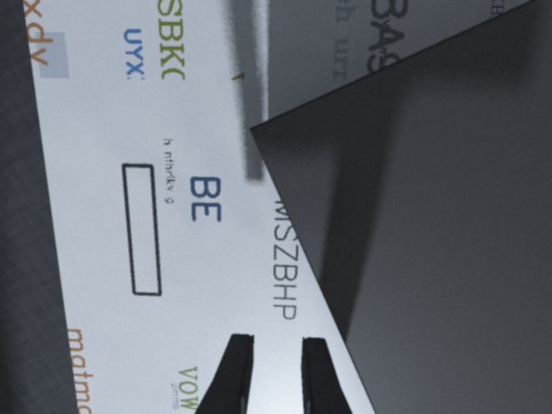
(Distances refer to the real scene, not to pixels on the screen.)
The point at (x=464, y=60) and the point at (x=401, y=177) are 0.033 metres apart.
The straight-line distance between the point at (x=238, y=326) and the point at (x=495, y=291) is 0.123 metres.
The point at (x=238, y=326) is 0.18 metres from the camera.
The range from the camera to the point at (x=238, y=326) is 0.18 metres.
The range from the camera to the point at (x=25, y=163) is 0.169 metres.
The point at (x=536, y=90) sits 0.087 metres from the camera.
